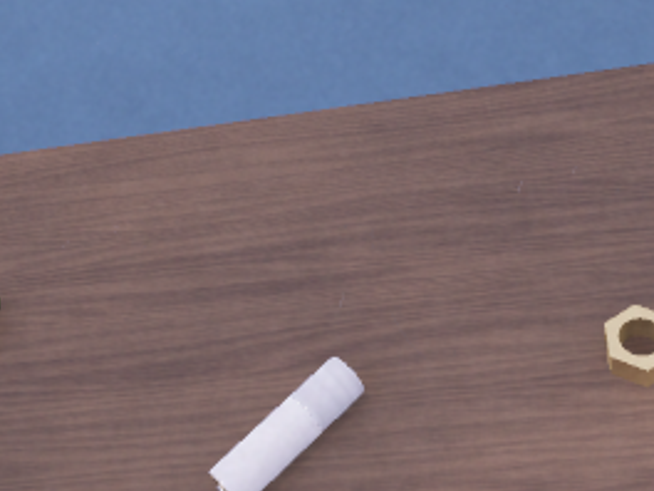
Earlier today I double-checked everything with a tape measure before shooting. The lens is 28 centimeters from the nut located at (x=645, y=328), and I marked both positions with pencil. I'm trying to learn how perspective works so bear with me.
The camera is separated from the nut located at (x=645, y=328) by 28 centimeters.
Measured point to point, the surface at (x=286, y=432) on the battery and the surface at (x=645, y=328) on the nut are 10.6 centimeters apart.
